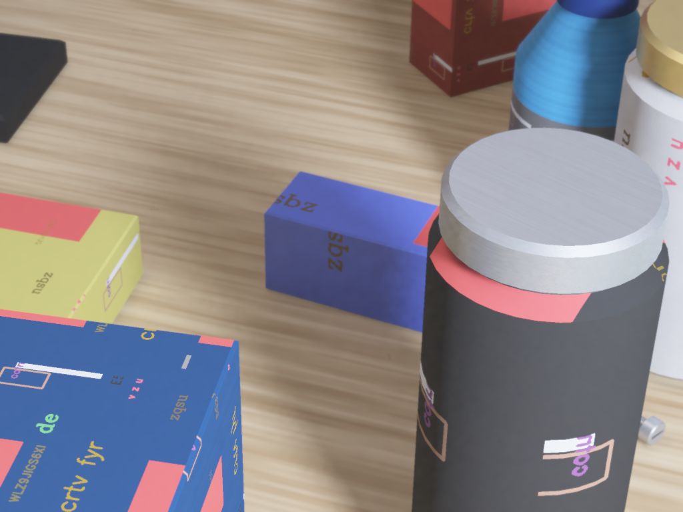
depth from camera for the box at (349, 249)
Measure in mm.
about 558 mm
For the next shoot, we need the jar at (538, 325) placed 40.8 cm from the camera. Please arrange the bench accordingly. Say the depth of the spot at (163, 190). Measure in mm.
about 642 mm
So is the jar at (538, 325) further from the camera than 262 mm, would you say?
yes
